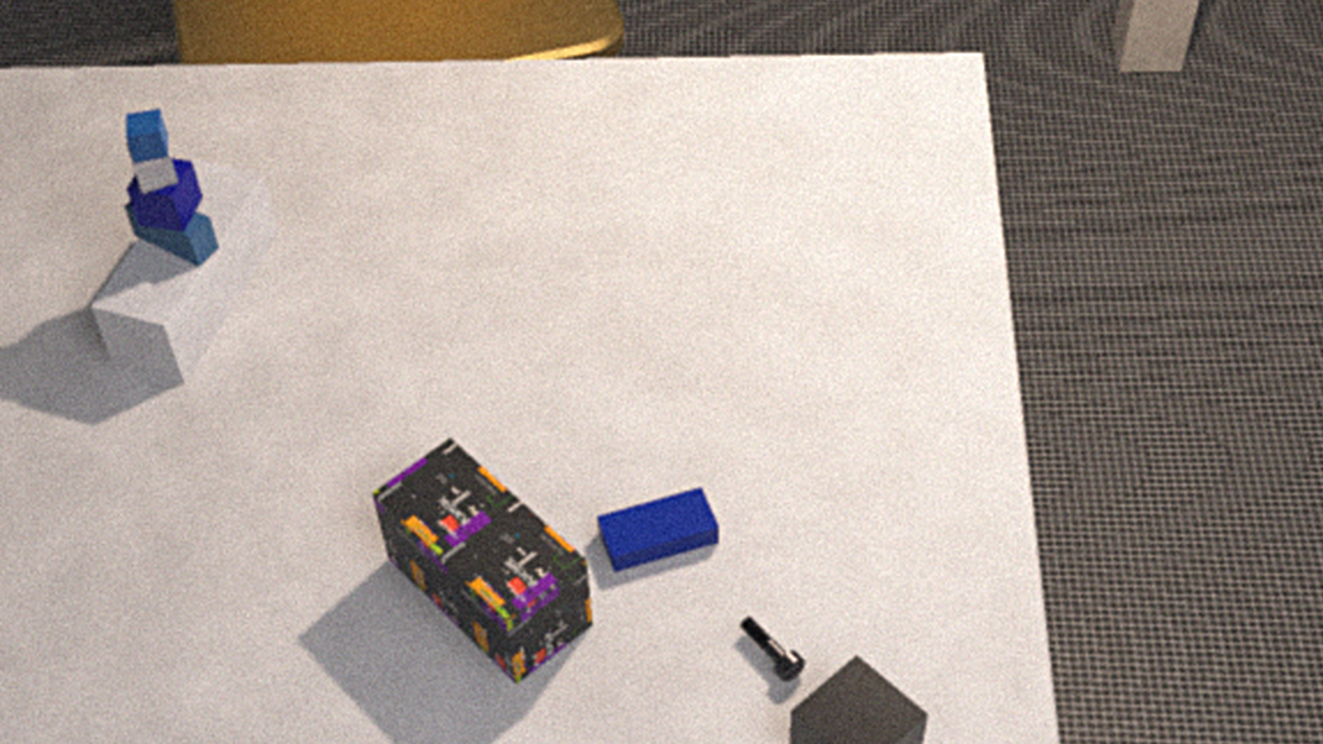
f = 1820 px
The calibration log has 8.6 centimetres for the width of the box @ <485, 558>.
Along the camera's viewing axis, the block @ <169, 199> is 125.8 centimetres out.
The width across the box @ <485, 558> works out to 8.6 centimetres.
